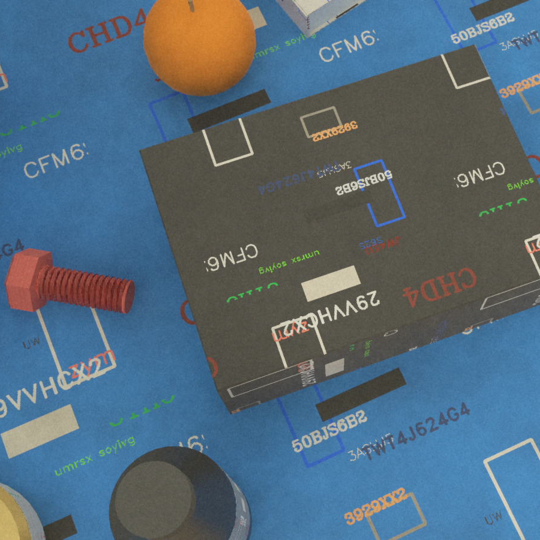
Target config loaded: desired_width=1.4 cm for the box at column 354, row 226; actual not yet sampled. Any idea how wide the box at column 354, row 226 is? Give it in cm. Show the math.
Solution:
Distance ≈ 50.0 cm
Edge pixels: (182, 283), (531, 166)
Size in the image = √((531 − 182)² + (283 − 166)²) = 368 px
Focal length ≈ 960 px
Physical size = distance × size in the image ÷ focal length = 50.0 × 368 ÷ 960 = 19.2 cm
